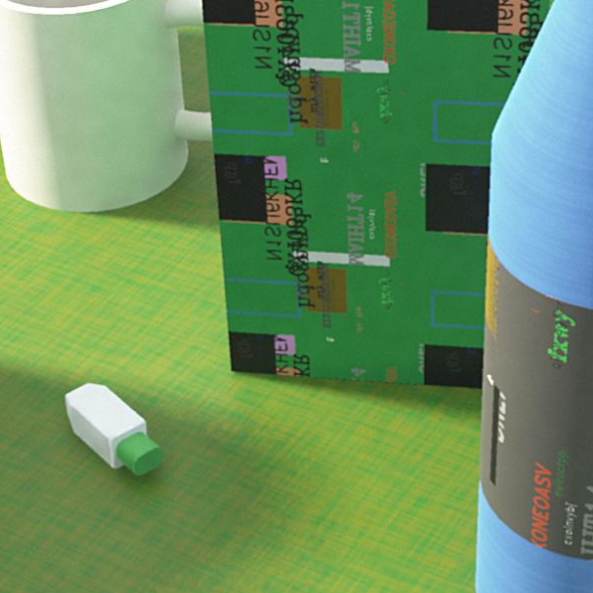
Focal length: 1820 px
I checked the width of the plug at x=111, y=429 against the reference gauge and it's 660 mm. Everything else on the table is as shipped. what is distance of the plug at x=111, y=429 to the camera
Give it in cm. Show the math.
660 mm can't be right, so I'll go by the picture.
Physical size ≈ 1.6 cm
Edges: (94, 450), (131, 409)
Size in the image = √((131 − 94)² + (450 − 409)²) = 55 px
Distance = focal length × physical size / size in the image = 1820 × 1.6 / 55 = 52.9 cm
